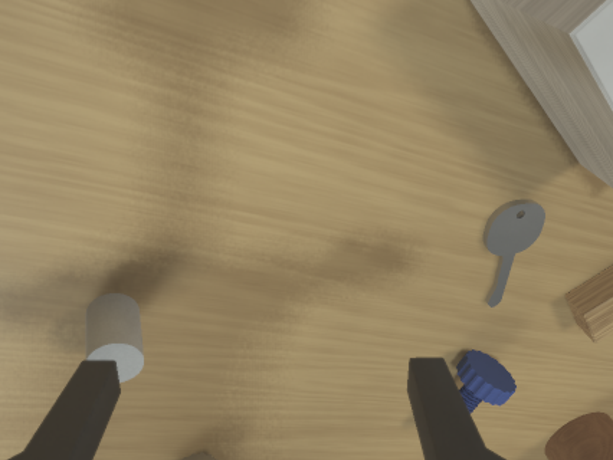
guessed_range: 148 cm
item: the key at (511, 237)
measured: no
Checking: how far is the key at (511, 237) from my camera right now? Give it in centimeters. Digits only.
26.4
